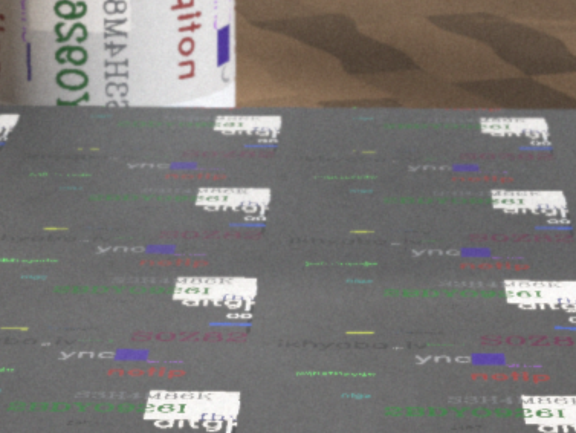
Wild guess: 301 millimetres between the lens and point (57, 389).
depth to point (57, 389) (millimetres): 364
